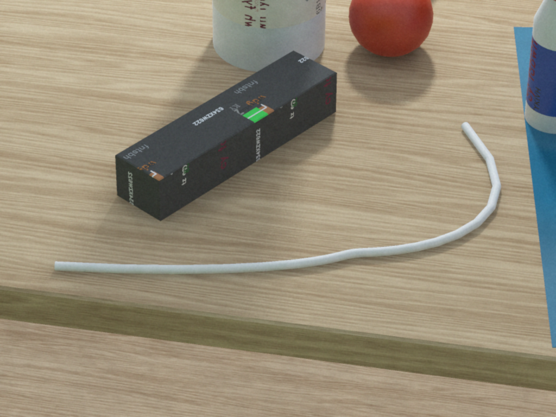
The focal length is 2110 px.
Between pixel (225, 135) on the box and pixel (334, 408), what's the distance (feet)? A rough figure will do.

approximately 4 ft

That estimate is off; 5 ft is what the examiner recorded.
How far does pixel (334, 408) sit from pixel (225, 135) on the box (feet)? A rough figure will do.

5 ft

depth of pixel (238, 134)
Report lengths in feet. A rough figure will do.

approximately 6 ft

